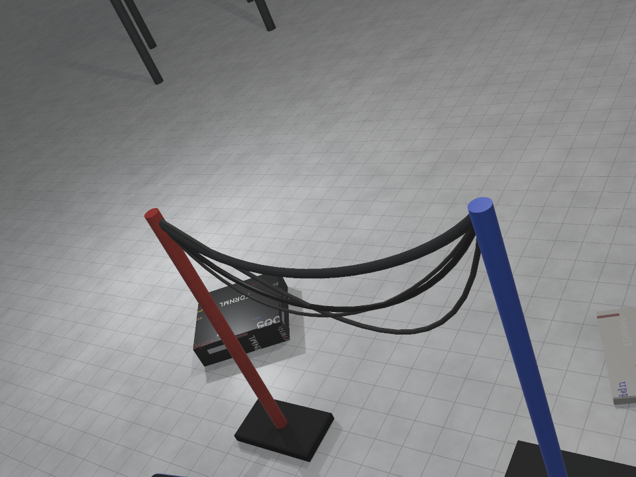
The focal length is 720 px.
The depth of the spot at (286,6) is 91 inches.
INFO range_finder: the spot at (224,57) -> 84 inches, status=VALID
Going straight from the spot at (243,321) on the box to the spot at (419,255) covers 22 inches.
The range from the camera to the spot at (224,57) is 84 inches.
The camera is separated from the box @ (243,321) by 42 inches.
